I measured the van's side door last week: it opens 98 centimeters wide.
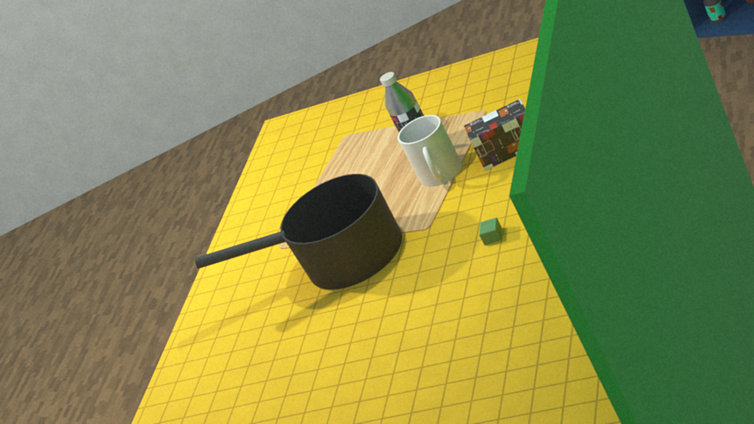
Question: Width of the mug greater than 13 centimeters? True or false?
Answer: False.

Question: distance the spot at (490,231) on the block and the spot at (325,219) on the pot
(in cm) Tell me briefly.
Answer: Straight line: 38 centimeters.

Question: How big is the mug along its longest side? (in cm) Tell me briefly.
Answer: 14 centimeters or so.

